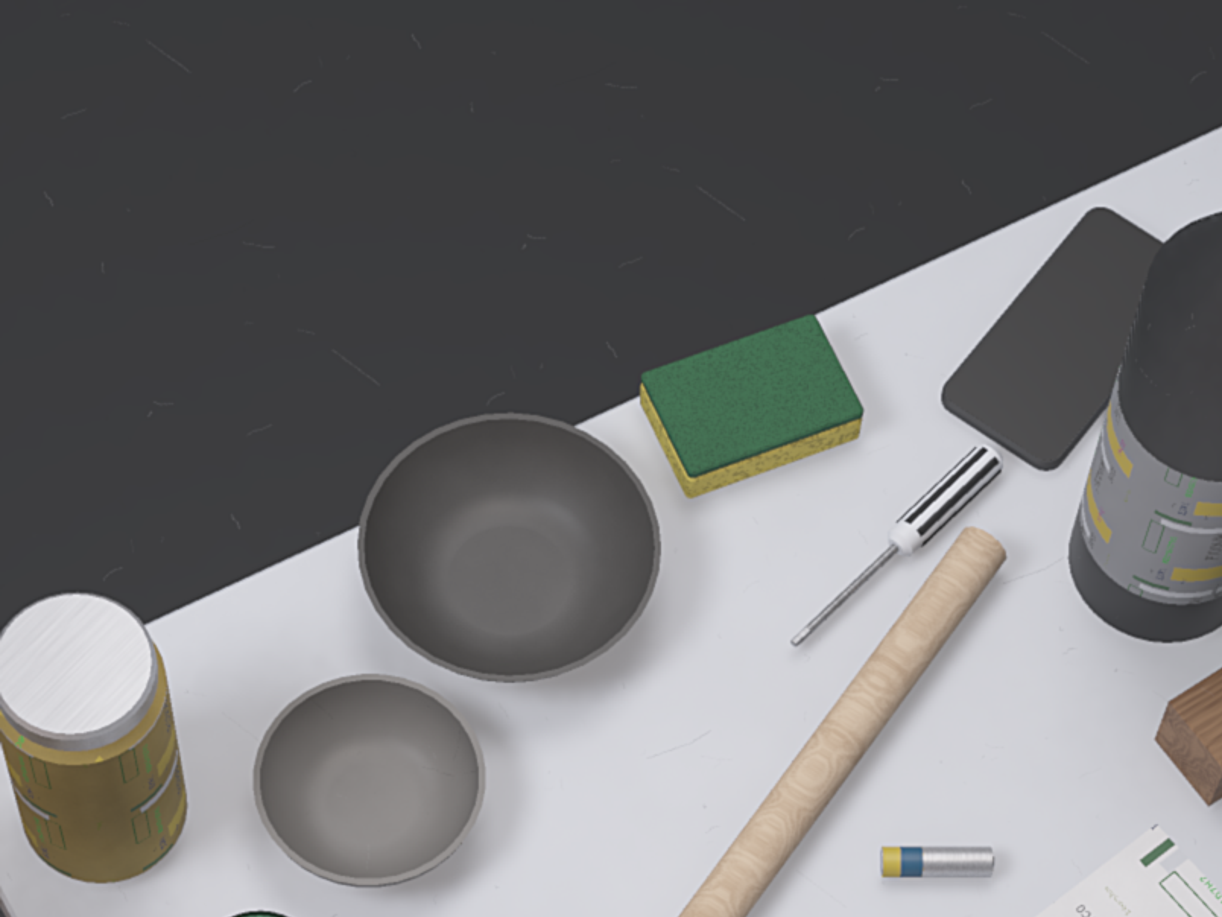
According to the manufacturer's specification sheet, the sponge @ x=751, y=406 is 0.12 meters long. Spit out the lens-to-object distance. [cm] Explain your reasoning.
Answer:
Actual size = 12.0 cm (given)
Opposite edges: (658, 439), (844, 372)
Size in pixels = √((844 − 658)² + (439 − 372)²) = 198 px
Focal length ≈ 3830 px
Distance = focal length × actual size / size in pixels = 3830 × 12.0 / 198 = 232.1 cm
